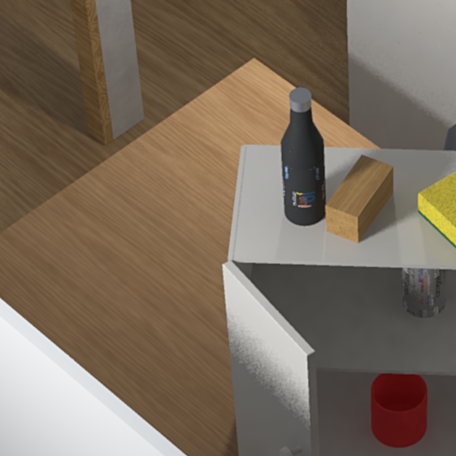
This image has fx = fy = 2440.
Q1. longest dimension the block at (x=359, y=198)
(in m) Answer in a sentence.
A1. The longest visible dimension of the block at (x=359, y=198) is 0.12 metres.

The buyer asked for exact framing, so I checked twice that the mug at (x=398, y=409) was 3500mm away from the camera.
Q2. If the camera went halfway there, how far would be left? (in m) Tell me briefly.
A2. That would be 1.75 metres.

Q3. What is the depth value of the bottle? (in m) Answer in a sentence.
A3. Seen from the camera, the bottle lies at a depth of 3.06 metres.

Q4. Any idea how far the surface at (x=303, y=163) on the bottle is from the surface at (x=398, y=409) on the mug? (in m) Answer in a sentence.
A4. The segment joining the surface at (x=303, y=163) on the bottle and the surface at (x=398, y=409) on the mug has a length of 0.56 metres.

